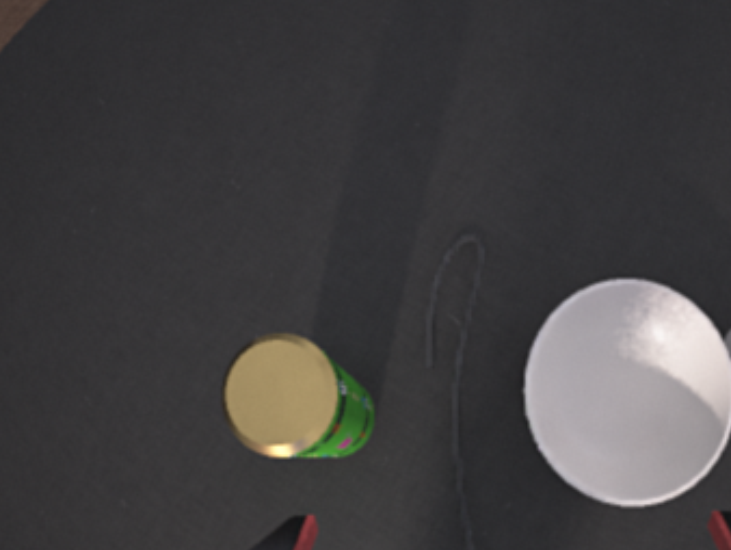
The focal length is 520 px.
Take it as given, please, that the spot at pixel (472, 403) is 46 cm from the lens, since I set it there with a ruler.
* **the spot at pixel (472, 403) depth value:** 46 cm
